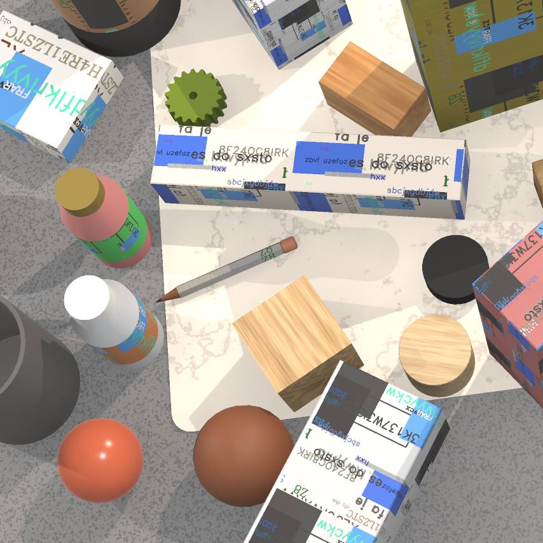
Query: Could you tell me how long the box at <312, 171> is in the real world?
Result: Approximately 221 mm
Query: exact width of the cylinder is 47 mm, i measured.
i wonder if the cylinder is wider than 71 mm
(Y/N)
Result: N
